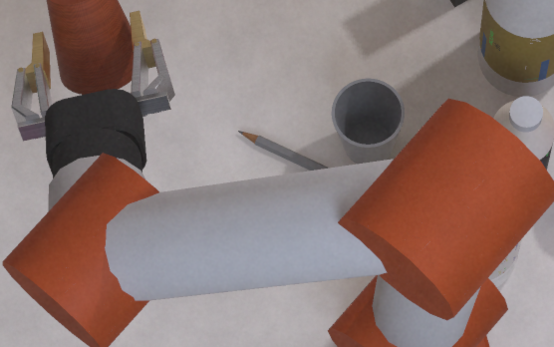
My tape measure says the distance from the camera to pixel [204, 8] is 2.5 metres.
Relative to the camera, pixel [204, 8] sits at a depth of 2.5 metres.
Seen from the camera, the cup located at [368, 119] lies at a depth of 2.44 metres.
